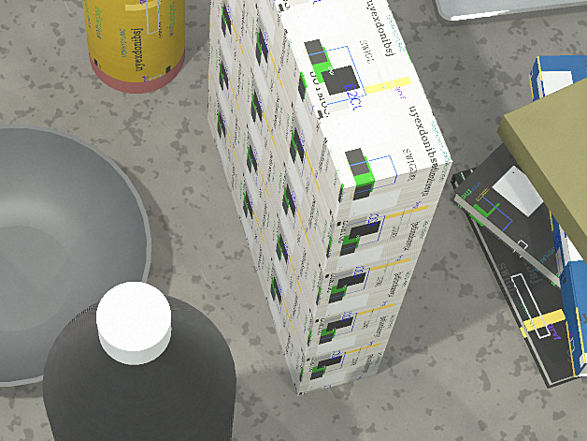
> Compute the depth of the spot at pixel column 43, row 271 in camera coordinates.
The depth is 0.889 metres.
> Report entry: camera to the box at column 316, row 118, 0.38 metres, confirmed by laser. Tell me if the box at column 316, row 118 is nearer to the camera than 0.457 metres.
yes
